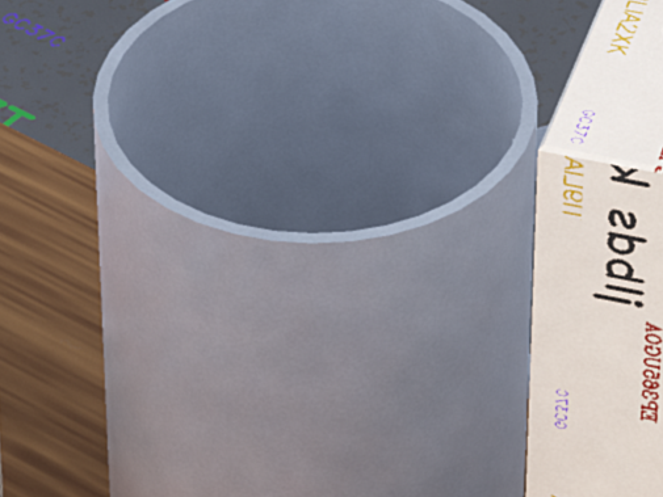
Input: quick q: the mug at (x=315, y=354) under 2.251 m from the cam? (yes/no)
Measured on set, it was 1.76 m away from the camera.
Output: yes
